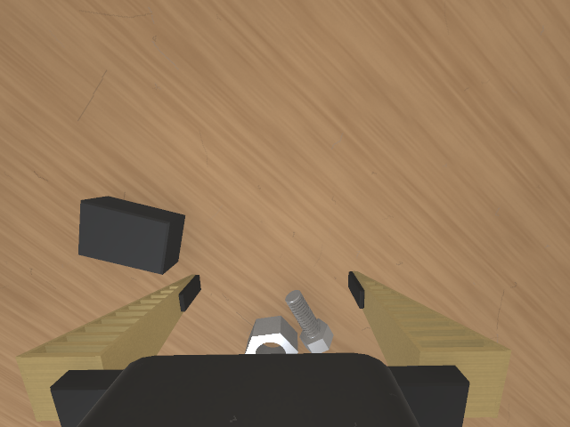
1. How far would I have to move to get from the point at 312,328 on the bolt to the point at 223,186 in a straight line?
Approx. 10.9 cm.
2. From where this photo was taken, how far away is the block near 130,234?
Approx. 12 cm.
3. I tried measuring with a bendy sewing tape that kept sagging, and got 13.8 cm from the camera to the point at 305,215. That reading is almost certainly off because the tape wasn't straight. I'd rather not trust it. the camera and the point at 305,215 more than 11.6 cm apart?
Yes.
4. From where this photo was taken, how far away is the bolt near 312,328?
Approx. 13.9 cm.
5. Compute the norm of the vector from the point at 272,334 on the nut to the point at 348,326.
Approx. 5.8 cm.
